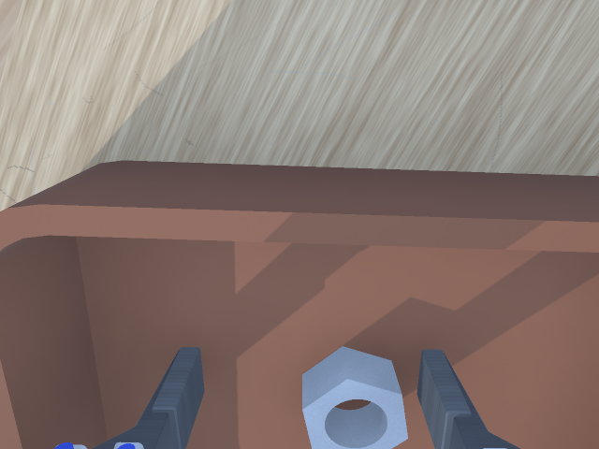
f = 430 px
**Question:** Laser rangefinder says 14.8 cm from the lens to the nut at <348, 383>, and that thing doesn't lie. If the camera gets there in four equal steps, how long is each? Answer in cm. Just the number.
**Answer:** 3.7

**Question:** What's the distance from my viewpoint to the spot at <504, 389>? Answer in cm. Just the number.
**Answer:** 17.2

